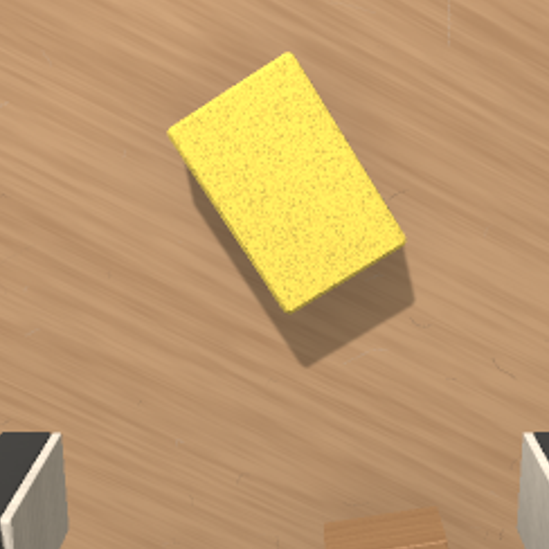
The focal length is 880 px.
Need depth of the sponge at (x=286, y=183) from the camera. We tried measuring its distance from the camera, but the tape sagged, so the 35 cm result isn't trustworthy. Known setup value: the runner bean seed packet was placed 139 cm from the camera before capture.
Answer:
around 39 cm
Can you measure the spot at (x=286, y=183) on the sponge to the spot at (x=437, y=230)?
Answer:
around 8 cm
